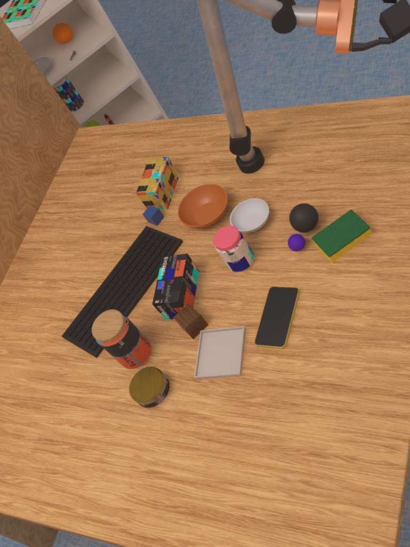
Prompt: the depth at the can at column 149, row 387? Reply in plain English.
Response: About 1.44 metres from the camera.

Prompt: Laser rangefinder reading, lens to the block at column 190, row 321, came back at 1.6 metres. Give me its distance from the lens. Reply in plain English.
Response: Depth: 1.6 metres.

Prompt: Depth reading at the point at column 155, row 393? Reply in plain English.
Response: It's 1.54 metres away.

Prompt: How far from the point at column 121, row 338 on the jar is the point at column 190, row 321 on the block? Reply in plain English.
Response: I get 0.17 metres.

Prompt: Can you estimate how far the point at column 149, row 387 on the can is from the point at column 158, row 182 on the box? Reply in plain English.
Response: It comes to 0.61 metres.

